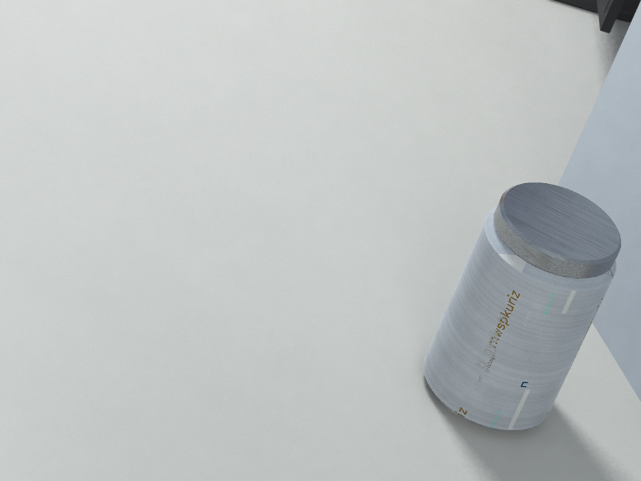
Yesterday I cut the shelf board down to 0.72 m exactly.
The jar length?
Maybe 0.16 m.

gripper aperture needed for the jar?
Approximately 0.09 m.

